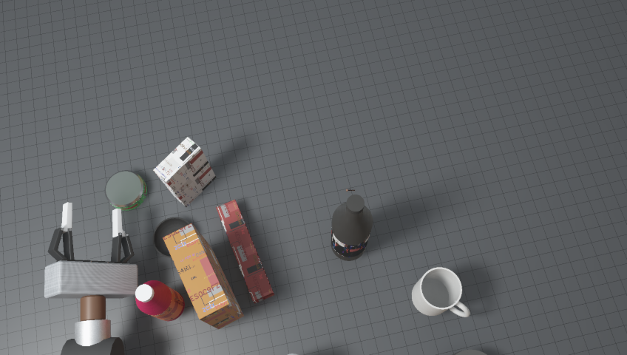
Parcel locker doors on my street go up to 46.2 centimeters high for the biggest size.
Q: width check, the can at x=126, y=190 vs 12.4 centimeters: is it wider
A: no
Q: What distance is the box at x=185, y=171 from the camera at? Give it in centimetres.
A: 117.5 centimeters
